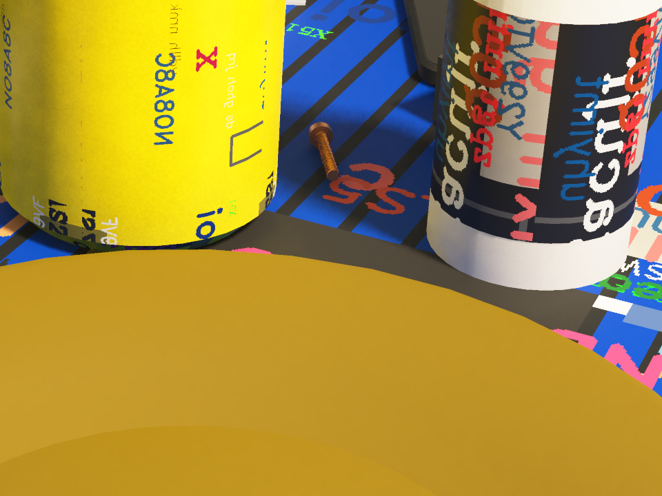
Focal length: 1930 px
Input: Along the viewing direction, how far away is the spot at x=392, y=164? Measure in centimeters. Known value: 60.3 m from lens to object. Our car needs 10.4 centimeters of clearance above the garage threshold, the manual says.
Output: About 60.3 centimeters, going by the photo. Is 60.3 m a typo?
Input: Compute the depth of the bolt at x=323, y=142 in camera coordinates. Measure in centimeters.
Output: 60 centimeters
